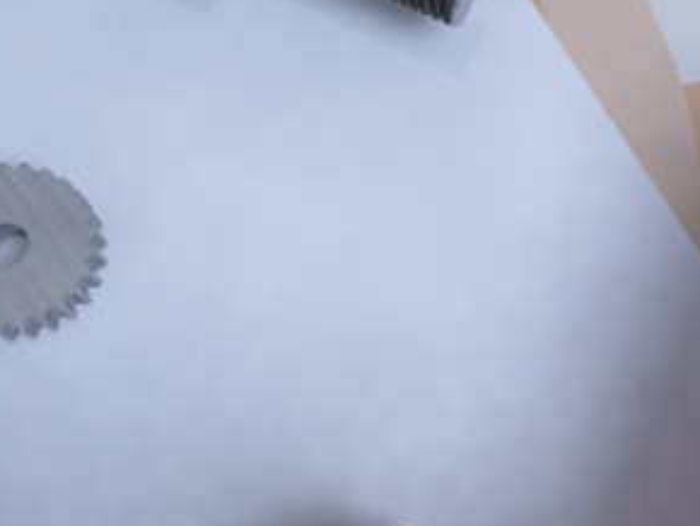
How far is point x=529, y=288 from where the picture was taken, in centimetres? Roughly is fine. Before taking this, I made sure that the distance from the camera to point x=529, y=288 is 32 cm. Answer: 32 cm.
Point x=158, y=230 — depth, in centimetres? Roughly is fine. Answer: 33 cm.
